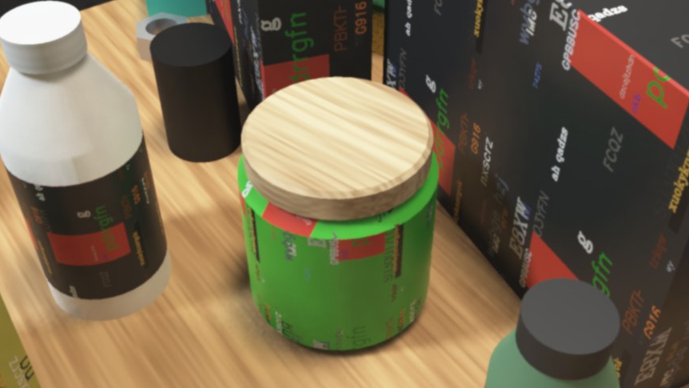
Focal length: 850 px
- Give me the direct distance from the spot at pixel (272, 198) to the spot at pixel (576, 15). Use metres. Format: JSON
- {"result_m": 0.13}
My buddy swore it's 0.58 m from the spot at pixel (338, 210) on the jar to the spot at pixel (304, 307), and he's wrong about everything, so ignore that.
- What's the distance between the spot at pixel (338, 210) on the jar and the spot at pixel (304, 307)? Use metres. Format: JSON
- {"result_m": 0.057}
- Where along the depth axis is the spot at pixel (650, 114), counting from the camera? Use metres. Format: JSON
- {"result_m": 0.277}
